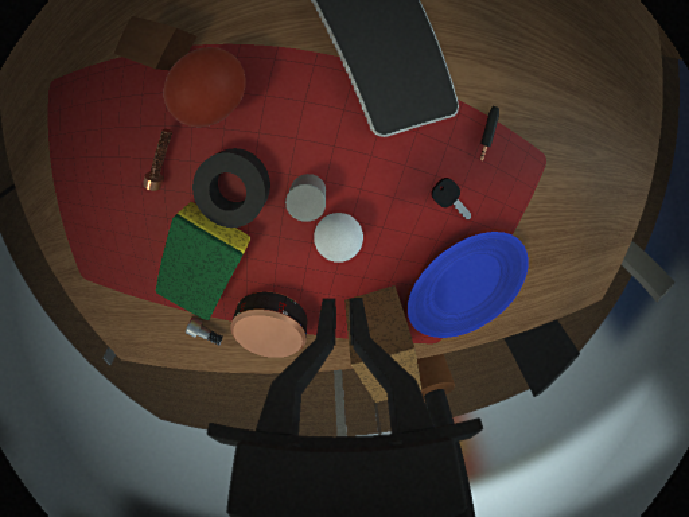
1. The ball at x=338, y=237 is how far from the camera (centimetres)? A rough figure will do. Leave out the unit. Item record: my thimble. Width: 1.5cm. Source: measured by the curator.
18
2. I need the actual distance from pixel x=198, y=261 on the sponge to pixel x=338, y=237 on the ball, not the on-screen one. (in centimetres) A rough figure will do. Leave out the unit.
12
